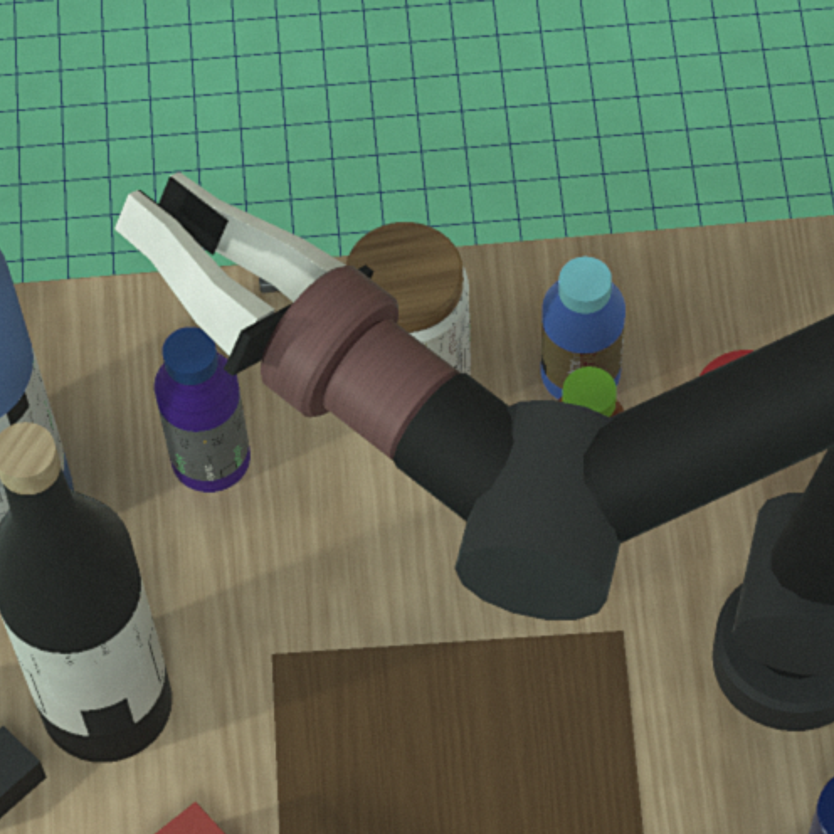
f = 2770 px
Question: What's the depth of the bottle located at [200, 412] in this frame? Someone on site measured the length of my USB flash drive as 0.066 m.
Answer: 1.57 m

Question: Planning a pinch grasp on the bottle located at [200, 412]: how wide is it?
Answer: 0.05 m

